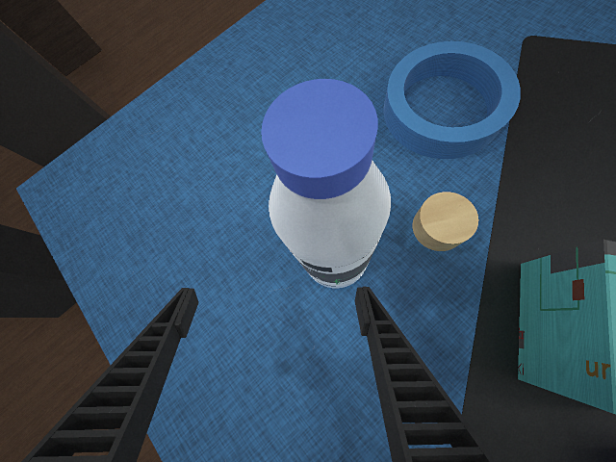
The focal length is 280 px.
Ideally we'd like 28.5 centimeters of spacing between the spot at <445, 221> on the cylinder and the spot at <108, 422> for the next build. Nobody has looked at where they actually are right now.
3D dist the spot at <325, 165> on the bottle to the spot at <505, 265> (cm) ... 20.2
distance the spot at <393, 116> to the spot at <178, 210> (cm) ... 20.6
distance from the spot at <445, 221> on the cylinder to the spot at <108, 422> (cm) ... 20.4
